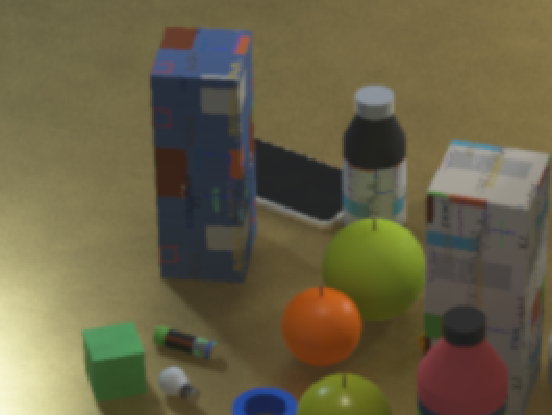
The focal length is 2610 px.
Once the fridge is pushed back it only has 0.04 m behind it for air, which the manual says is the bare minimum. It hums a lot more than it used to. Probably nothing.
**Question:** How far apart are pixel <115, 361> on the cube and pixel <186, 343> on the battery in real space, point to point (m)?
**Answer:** Roughly 0.07 m.

